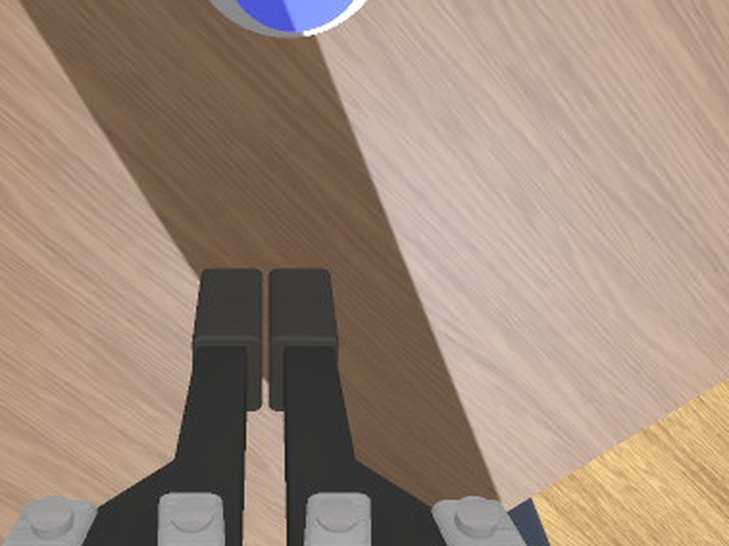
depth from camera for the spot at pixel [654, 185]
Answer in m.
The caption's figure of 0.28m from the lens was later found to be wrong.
0.34m.

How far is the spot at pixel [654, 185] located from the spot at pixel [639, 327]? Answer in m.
0.07m.

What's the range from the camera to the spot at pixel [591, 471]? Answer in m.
1.39m.

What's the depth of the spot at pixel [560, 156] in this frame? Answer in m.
0.32m.

